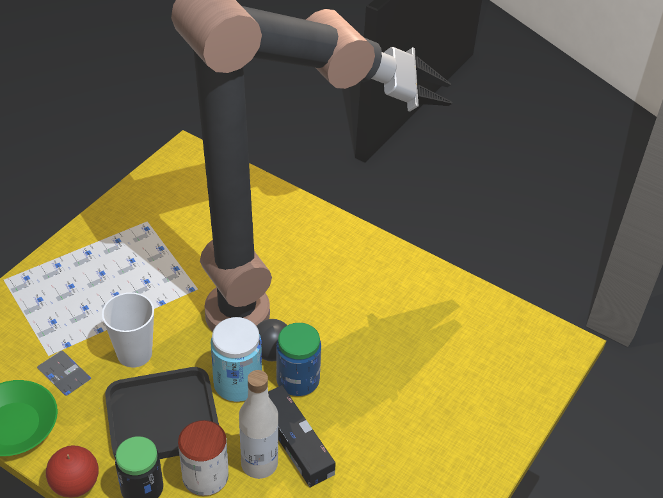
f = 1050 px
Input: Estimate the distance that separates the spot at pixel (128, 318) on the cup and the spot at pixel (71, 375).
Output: 0.14 meters
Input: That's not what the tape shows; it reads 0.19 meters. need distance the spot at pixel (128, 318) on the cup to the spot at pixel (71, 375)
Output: 0.19 meters
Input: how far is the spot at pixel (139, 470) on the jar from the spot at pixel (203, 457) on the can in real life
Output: 0.14 meters
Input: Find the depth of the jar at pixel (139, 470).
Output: 2.19 meters
